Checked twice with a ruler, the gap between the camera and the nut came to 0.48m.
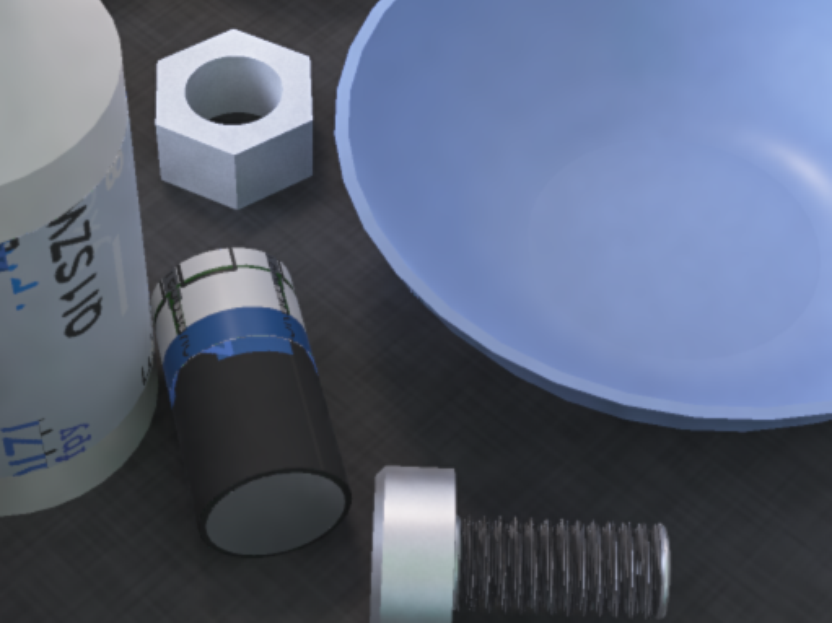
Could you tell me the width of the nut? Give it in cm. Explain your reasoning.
Depth ≈ 48.0 cm (from the question)
Endpoints: (157, 119), (311, 119)
Size in the image = 311 − 157 = 154 px
Focal length ≈ 1930 px
Actual size = depth × size in the image / focal length = 48.0 × 154 / 1930 = 3.8 cm
